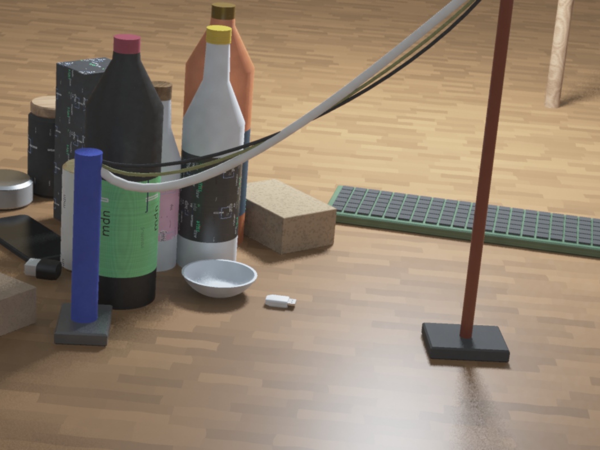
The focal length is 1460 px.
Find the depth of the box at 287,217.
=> Relative to the camera, the box at 287,217 sits at a depth of 1.88 m.
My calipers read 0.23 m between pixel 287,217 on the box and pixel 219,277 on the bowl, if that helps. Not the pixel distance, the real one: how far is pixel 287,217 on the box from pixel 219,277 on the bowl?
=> The straight-line distance between pixel 287,217 on the box and pixel 219,277 on the bowl is 0.23 m.
